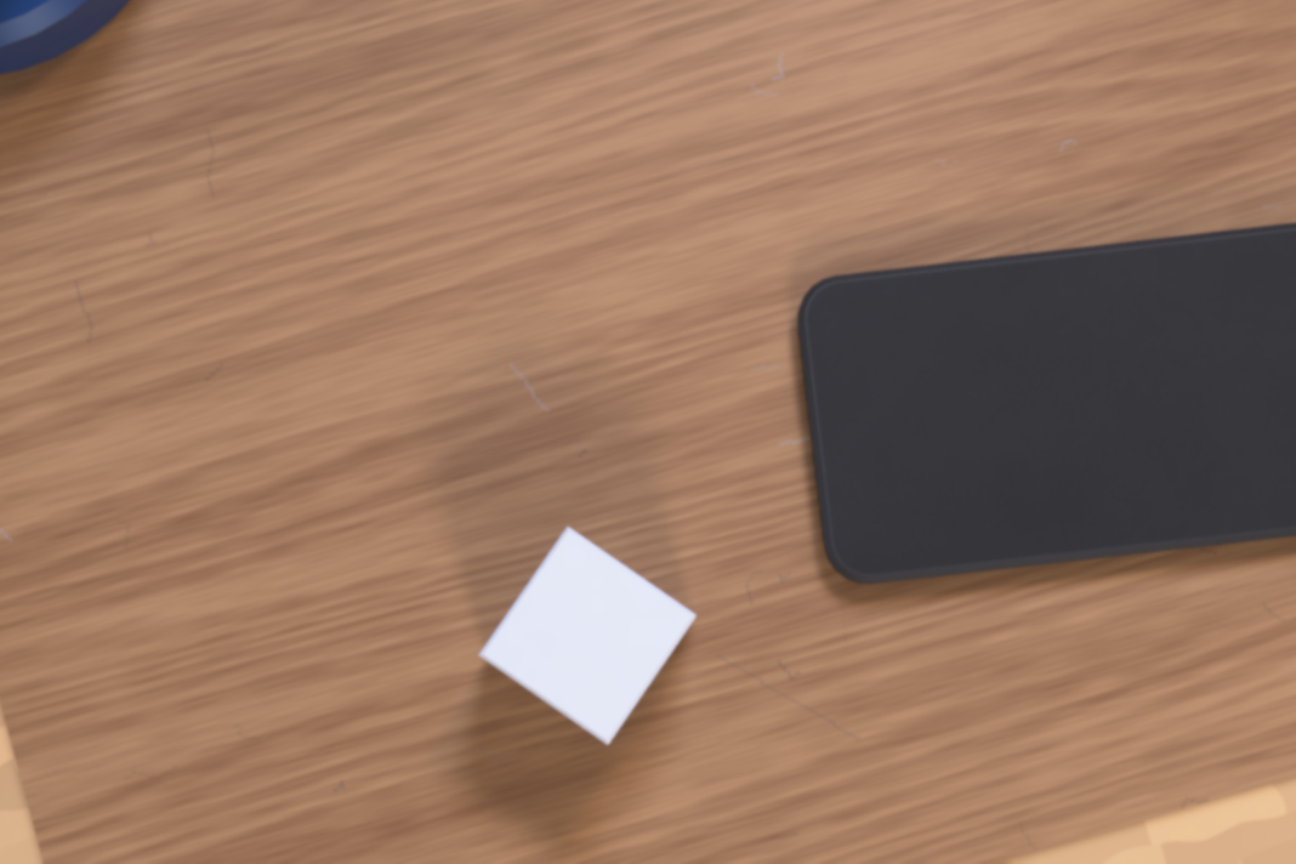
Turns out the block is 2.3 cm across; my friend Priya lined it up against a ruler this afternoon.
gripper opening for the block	2.3 cm
